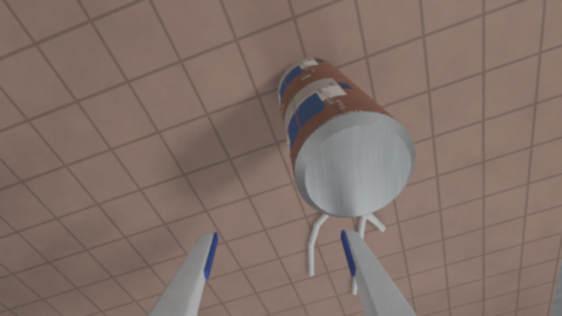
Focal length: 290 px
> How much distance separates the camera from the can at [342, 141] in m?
~0.114 m.
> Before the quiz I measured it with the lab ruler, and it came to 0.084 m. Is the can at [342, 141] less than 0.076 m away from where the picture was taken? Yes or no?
No.
